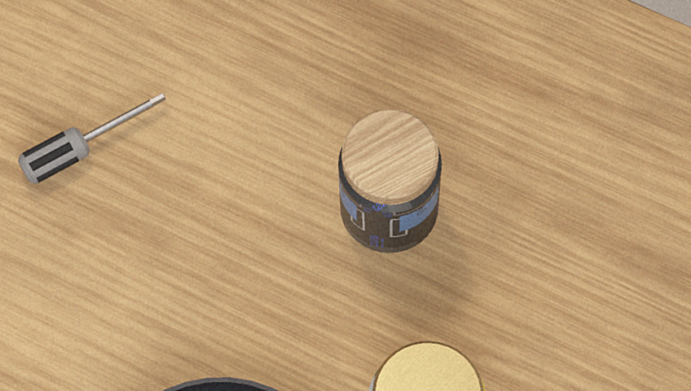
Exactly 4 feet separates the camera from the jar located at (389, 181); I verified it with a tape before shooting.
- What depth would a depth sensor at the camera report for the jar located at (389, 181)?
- 4 feet
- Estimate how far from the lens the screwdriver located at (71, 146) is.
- 4.3 feet
